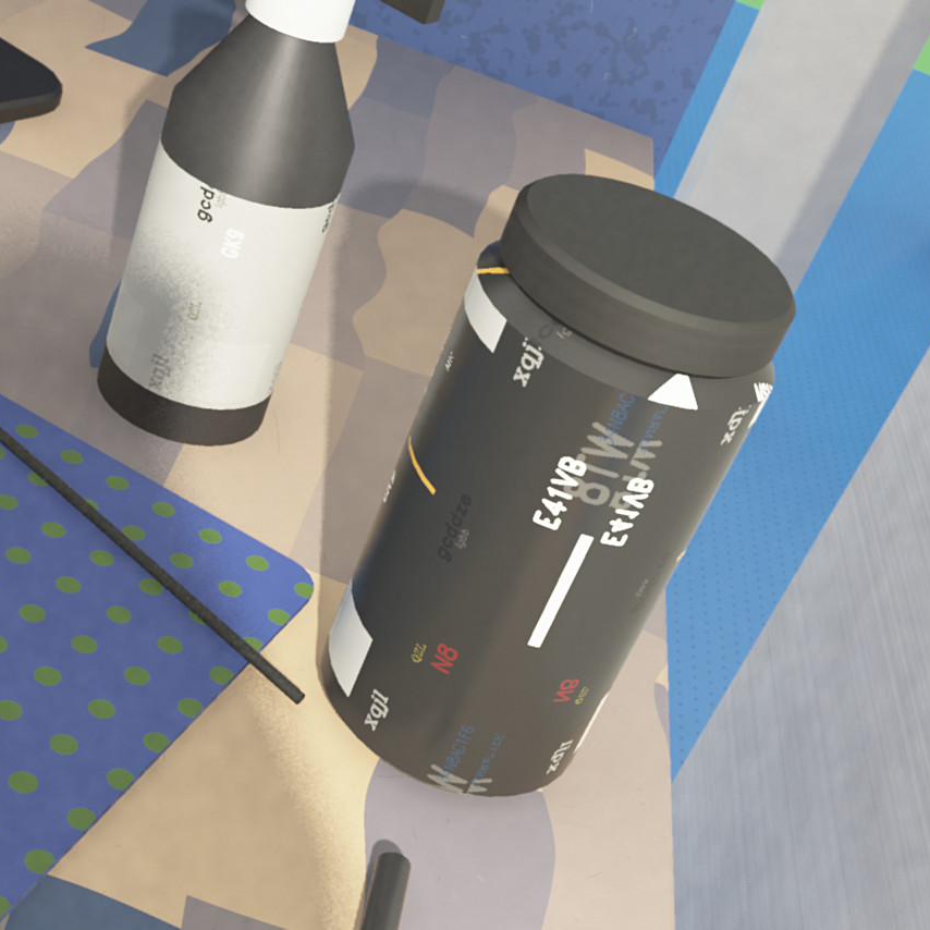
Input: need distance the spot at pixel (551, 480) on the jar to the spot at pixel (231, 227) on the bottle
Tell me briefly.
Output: 157 mm or so.
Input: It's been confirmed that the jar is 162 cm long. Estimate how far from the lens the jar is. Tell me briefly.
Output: Maybe 365 mm.
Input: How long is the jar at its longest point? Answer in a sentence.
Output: 162 cm can't be right. It looks like about 162 mm.
